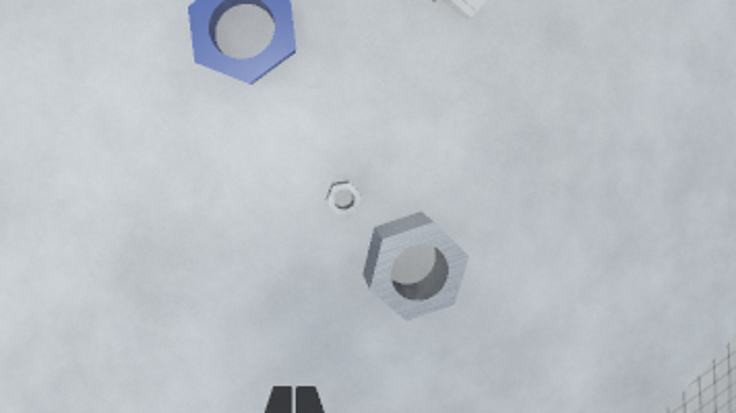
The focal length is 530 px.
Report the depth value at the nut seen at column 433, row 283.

230 mm, roughly.

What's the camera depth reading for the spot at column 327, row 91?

Around 216 mm.

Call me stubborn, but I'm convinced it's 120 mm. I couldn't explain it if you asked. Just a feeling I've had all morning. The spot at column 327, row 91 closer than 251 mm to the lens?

yes

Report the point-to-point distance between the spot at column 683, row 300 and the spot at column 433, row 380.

Estimated: 159 mm.

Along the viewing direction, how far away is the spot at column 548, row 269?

Its depth is about 250 mm.

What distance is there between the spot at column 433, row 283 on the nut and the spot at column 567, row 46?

About 127 mm apart.

